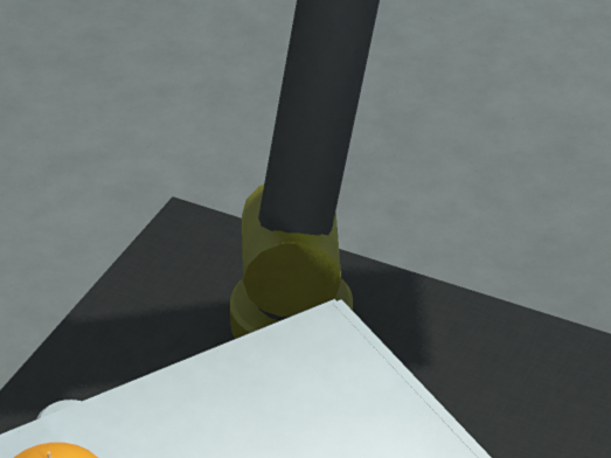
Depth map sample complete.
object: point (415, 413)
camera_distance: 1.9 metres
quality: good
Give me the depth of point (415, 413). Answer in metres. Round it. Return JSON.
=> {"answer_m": 1.9}
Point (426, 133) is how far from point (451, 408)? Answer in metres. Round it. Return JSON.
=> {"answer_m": 2.1}
